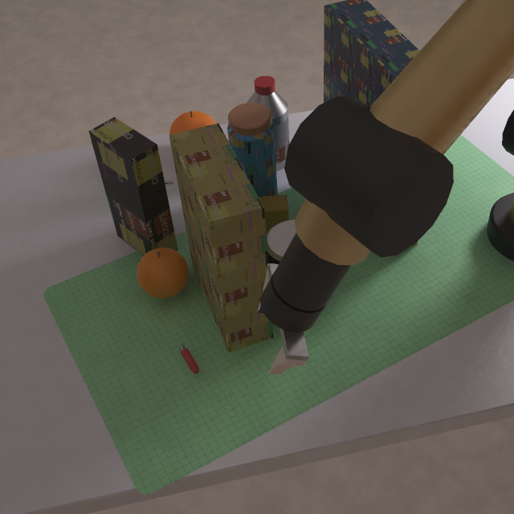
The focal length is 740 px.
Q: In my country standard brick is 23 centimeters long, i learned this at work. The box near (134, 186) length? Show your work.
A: Depth: about 95.6 cm
Edges: (117, 119), (153, 249)
Apparent size = sqrt((153 - 117)^2 + (249 - 119)^2) = 135 px
Actual size = depth * apparent size / focal length = 95.6 * 135 / 740 = 17.4 cm
